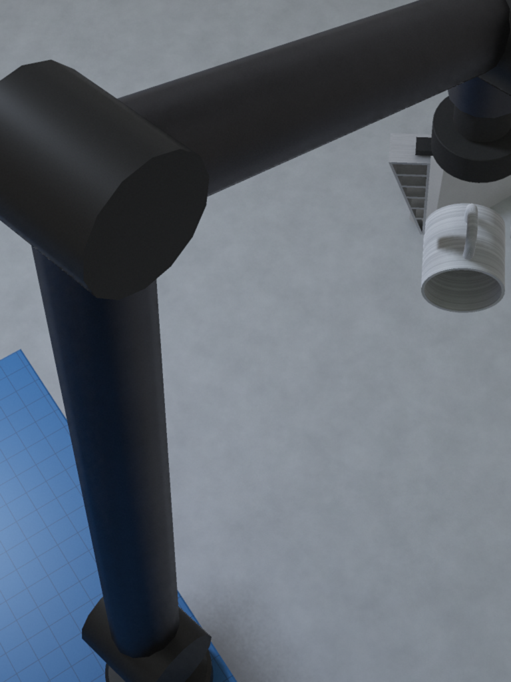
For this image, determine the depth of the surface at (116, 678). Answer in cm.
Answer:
about 106.5 cm
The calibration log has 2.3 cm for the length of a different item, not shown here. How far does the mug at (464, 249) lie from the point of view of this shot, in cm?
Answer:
about 101.4 cm
